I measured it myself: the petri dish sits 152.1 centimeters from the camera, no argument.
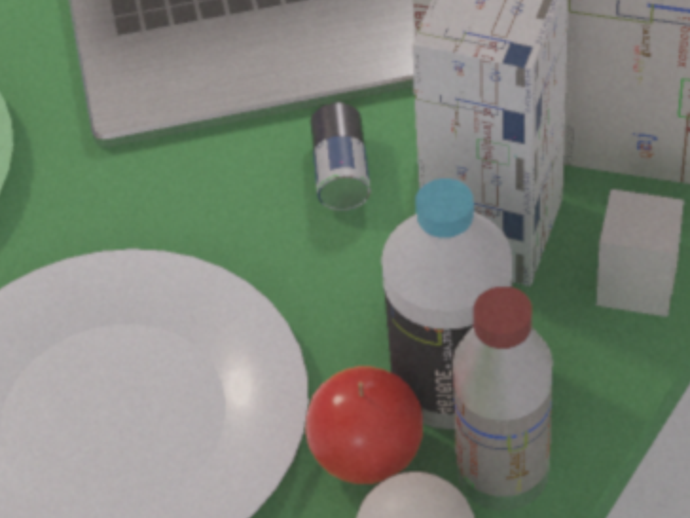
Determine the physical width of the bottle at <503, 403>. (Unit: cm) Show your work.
Distance ~ 104.6 cm
Opposite edges: (455, 398), (550, 398)
Span in pixels = 550 - 455 = 95 px
Focal length ~ 2010 px
Physical span = distance * span in pixels / focal length = 104.6 * 95 / 2010 = 4.9 cm
